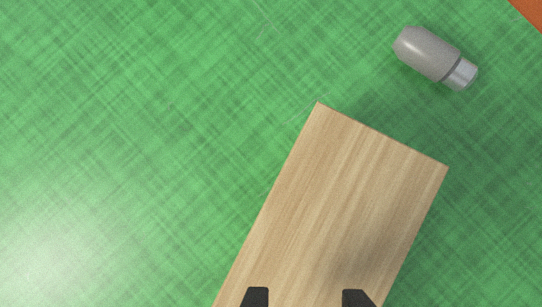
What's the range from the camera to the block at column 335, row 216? 128 millimeters
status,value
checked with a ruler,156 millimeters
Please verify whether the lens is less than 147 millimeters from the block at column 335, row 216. No
